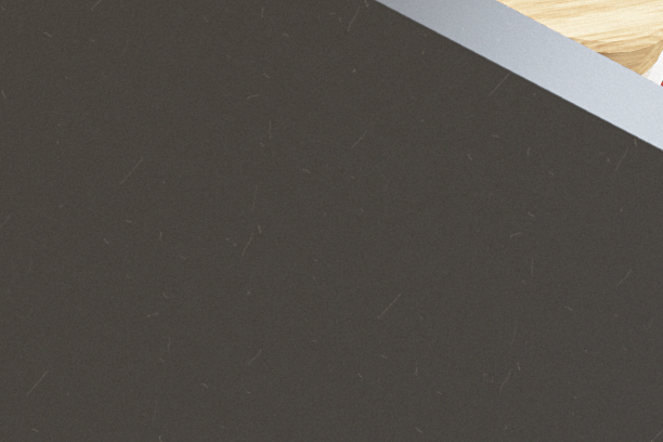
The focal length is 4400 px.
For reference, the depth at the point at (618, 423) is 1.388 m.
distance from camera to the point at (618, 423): 1.388 m
